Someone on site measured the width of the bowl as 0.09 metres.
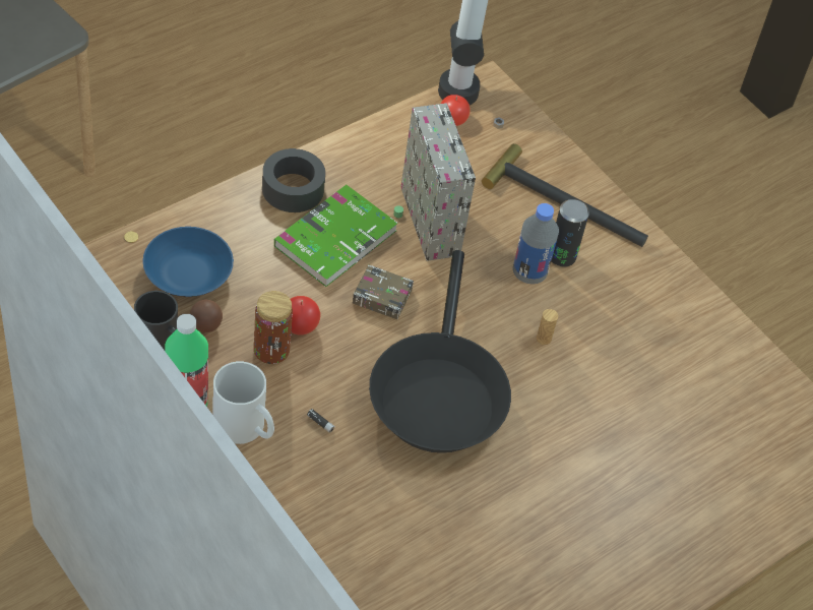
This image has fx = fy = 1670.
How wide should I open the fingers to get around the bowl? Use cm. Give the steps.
True size = 9.0 cm (your figure)
So the width is 9.0 cm.
